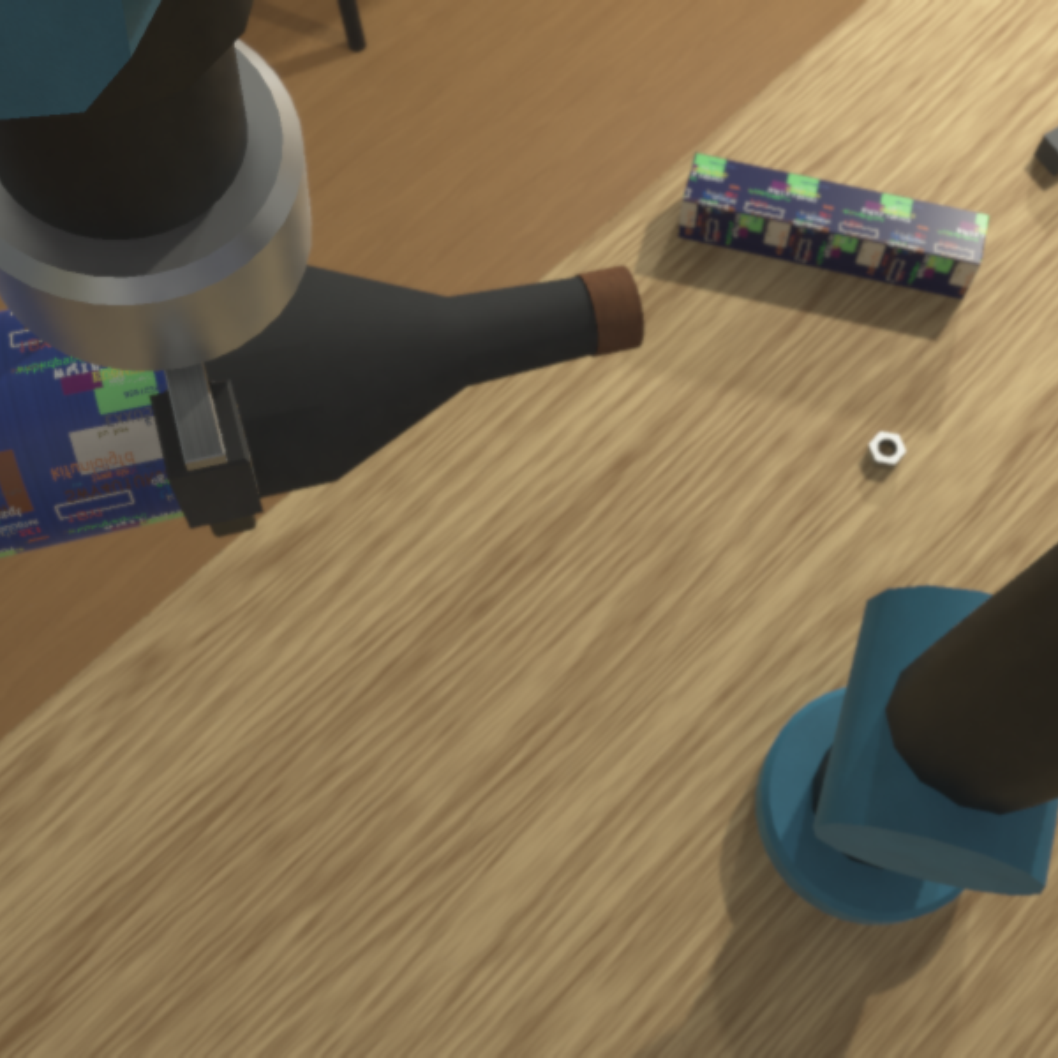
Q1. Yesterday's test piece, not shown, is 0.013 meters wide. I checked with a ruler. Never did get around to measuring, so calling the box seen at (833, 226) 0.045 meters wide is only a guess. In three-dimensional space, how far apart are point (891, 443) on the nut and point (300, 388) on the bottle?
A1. About 0.475 meters.

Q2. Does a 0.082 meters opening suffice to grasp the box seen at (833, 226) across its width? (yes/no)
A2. Yes.

